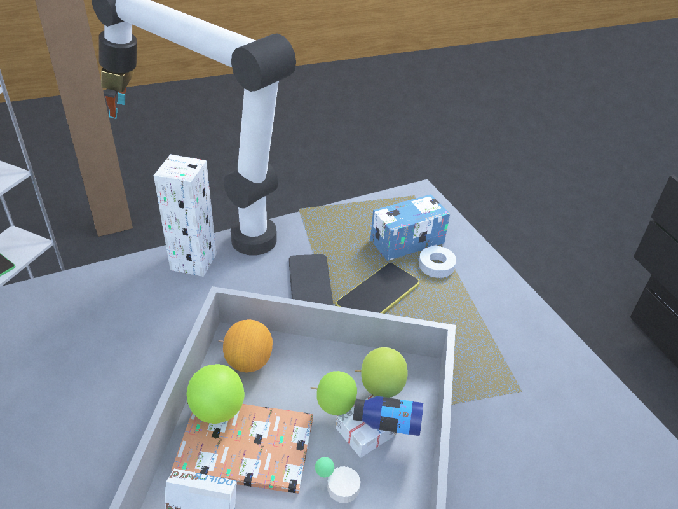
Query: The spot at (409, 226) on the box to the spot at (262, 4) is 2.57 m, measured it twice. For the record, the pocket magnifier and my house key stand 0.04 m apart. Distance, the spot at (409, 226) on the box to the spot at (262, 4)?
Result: 2.57 m.
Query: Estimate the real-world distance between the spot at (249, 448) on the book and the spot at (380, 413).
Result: 0.19 m.
